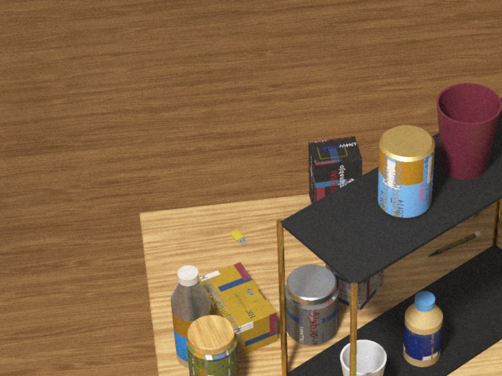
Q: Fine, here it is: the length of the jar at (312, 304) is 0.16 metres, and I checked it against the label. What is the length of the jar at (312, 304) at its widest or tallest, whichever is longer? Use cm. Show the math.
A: True size ≈ 16.0 cm (given)
No estimate is needed, so the answer is 16.0 cm.
